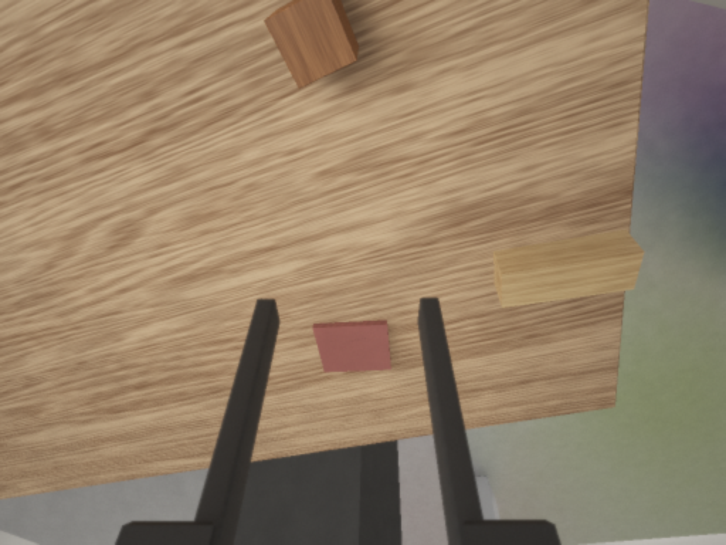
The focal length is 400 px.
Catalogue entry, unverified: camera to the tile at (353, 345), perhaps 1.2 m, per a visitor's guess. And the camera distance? 0.39 m
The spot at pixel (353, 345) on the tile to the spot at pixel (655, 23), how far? 1.139 m
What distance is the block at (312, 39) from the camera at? 0.194 m
